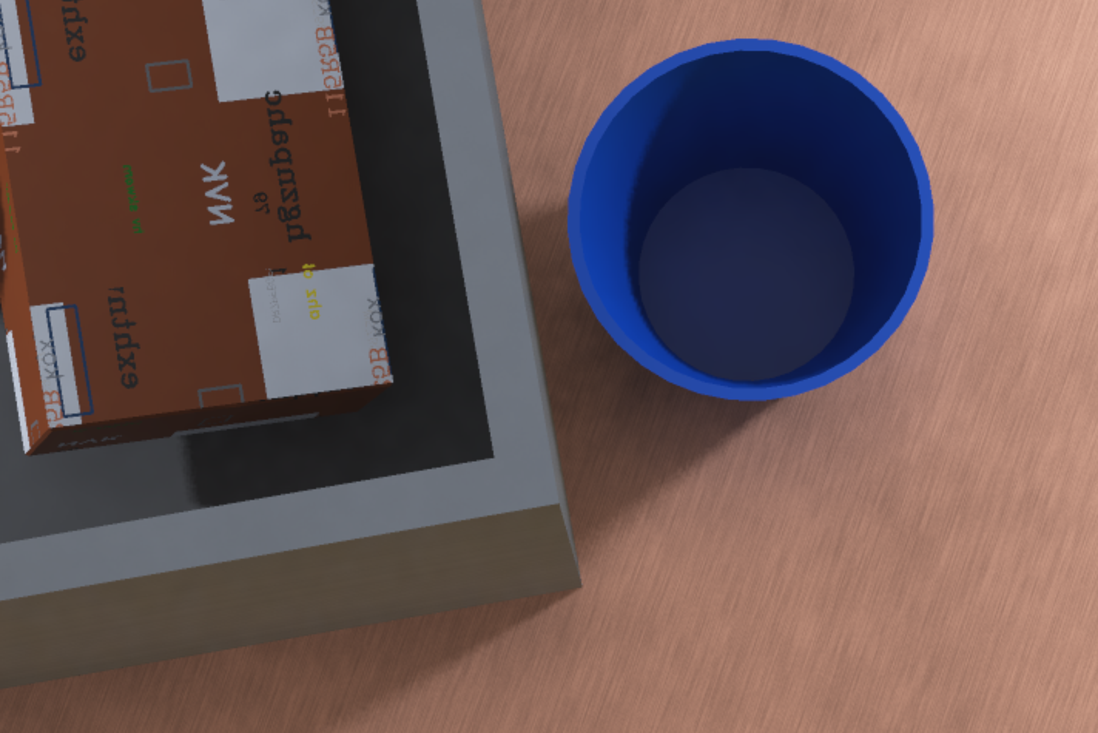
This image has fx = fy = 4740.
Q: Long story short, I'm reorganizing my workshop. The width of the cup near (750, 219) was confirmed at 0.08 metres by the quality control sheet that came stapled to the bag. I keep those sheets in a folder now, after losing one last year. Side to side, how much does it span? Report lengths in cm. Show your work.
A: Actual size ≈ 8.0 cm (given)
No estimate is needed, so the answer is 8.0 cm.
